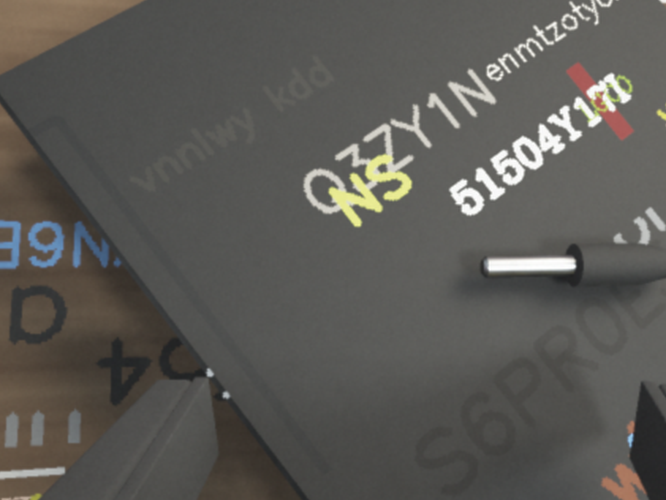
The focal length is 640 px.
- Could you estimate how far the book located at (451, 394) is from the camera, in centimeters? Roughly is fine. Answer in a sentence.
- The z-distance from the camera to the book located at (451, 394) is 11cm.
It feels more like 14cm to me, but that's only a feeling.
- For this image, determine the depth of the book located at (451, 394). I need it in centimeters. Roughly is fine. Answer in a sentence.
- Measured from the camera, the book located at (451, 394) is 11cm away.
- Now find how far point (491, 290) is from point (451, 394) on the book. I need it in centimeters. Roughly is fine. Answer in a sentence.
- Point (451, 394) on the book and point (491, 290) are 2cm apart.
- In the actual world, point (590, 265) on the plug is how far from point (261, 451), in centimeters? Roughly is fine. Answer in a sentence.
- Going straight from point (590, 265) on the plug to point (261, 451) covers 8cm.
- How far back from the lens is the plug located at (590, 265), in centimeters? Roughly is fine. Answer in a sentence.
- The range from the camera to the plug located at (590, 265) is 11cm.
